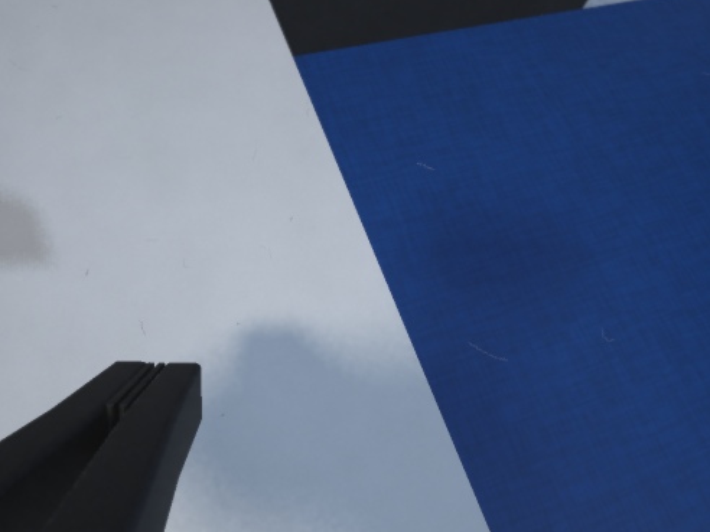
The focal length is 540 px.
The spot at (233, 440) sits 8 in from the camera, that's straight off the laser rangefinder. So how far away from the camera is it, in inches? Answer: 8
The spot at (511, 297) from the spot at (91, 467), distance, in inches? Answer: 8
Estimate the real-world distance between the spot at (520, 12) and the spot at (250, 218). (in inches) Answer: 27
